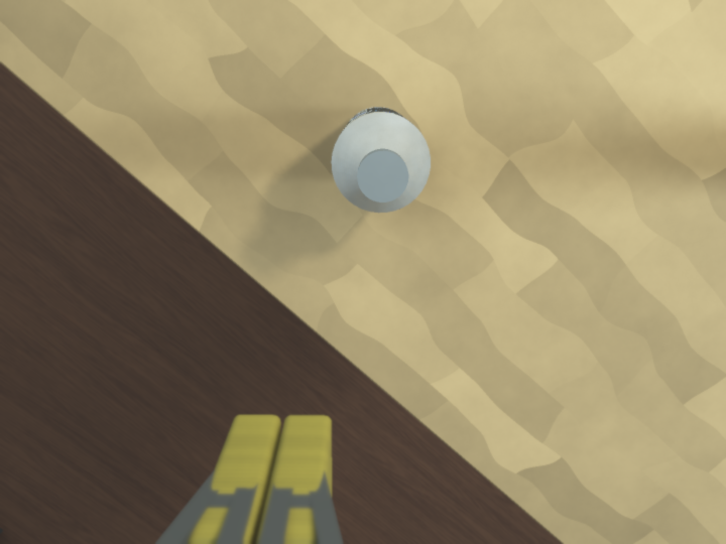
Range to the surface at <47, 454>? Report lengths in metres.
1.671
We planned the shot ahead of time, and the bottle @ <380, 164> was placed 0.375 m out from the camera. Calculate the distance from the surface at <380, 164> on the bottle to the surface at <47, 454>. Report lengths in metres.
1.798
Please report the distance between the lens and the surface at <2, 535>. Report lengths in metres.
1.87
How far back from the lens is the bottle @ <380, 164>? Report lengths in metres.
0.375
